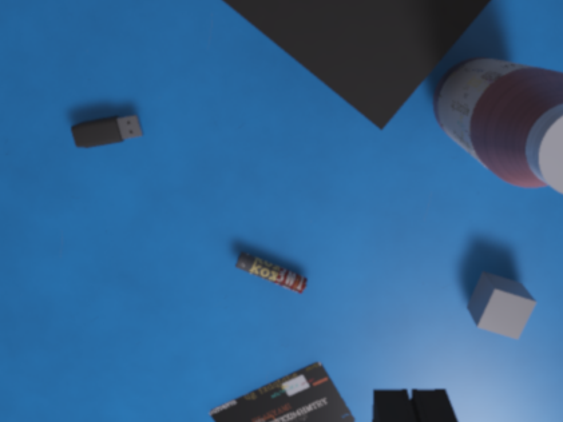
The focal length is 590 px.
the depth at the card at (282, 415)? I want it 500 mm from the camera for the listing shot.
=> 396 mm
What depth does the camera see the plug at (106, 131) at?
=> 336 mm
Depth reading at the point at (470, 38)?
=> 318 mm
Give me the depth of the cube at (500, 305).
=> 336 mm
